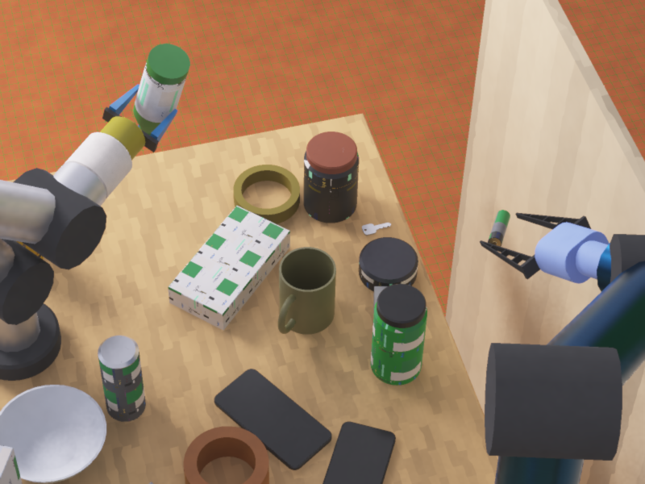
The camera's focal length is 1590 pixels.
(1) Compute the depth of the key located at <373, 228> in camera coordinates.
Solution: 236 cm
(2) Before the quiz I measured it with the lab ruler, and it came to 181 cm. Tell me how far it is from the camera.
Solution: 181 cm
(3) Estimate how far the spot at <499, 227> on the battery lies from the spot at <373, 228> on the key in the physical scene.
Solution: 26 cm
